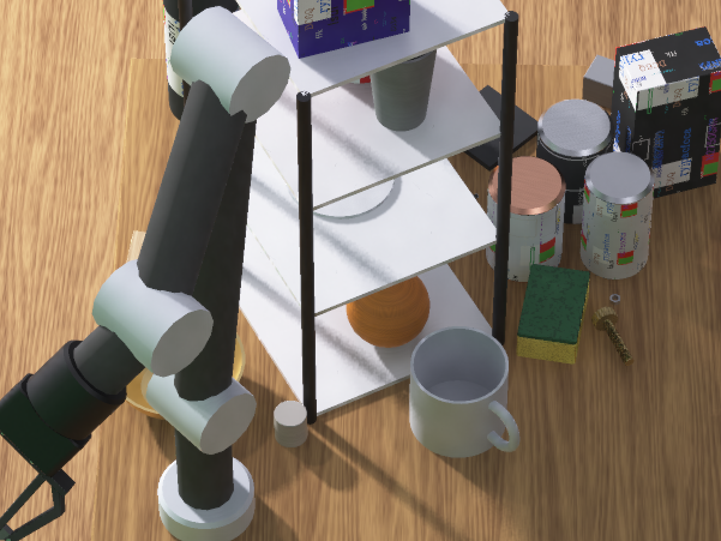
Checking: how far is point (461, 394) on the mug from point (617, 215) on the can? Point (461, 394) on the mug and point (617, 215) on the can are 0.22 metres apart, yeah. 0.22 metres
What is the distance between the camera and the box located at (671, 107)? about 3.7 metres
